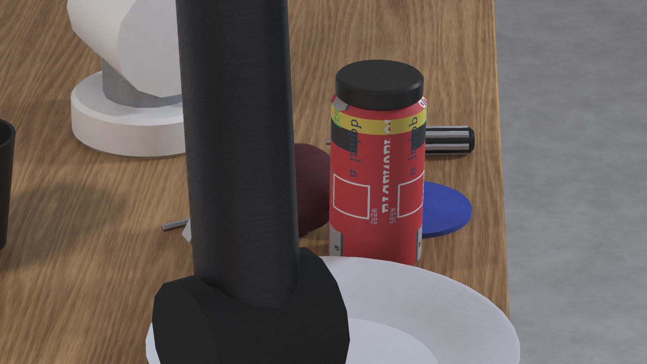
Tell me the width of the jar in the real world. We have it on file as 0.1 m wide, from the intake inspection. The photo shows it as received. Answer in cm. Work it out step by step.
True size = 10.0 cm (from the question)
No estimate is needed, so the answer is 10.0 cm.
